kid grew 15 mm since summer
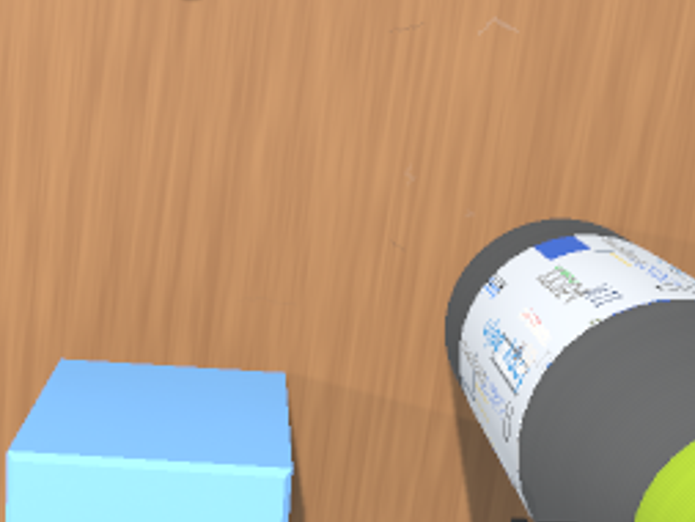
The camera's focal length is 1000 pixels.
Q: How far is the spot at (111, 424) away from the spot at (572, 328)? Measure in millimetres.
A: 76 mm
